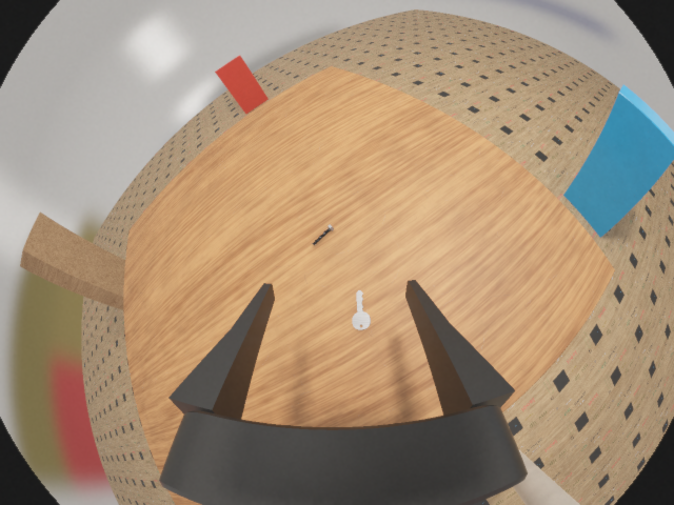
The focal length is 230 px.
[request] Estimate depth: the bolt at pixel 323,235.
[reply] 334 mm
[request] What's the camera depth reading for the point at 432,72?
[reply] 1577 mm
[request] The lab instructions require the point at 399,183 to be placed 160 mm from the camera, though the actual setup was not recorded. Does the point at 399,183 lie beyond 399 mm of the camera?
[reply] no
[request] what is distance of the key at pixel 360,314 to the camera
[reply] 275 mm
